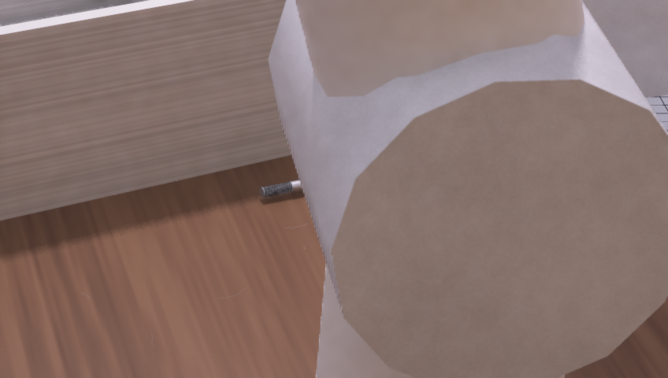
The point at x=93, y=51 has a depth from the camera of 79.8 centimeters.
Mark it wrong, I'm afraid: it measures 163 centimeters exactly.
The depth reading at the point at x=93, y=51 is 163 centimeters.
